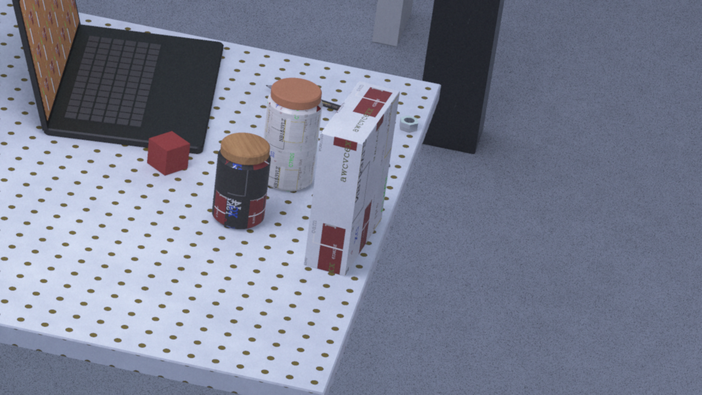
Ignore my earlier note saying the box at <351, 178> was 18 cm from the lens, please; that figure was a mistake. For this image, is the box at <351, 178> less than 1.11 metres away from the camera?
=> No
